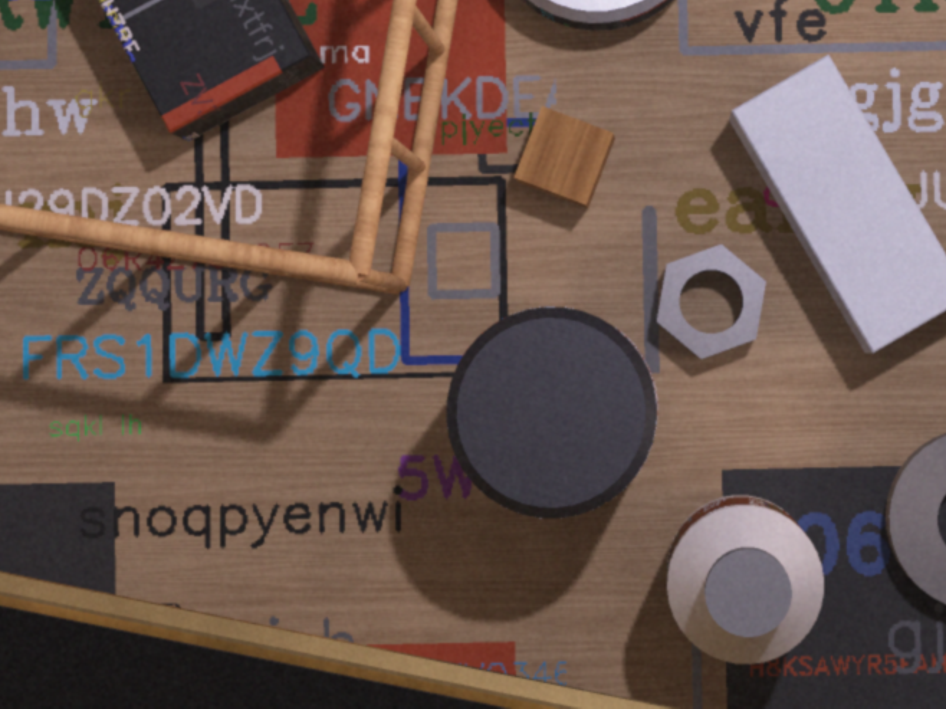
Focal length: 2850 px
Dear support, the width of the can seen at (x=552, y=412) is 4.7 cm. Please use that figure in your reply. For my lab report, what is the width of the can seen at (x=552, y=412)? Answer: 4.7 cm wide.
